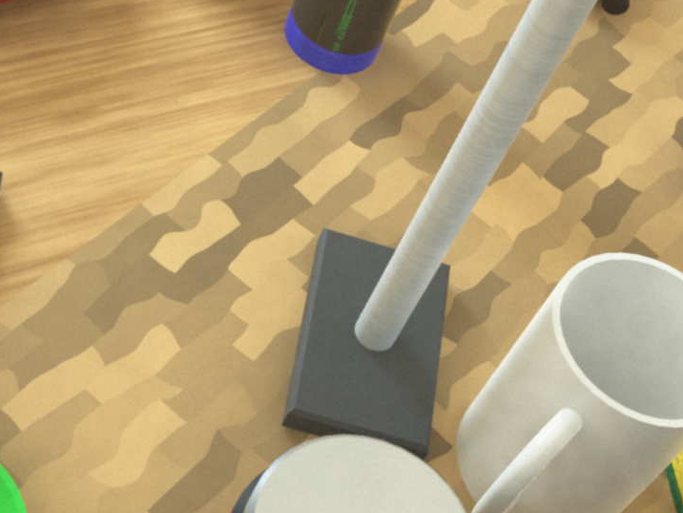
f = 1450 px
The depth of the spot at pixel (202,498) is 58.1 centimetres.
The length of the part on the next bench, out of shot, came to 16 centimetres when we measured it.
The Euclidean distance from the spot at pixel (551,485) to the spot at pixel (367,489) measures 12.1 centimetres.
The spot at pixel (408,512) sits 48.5 centimetres from the camera.
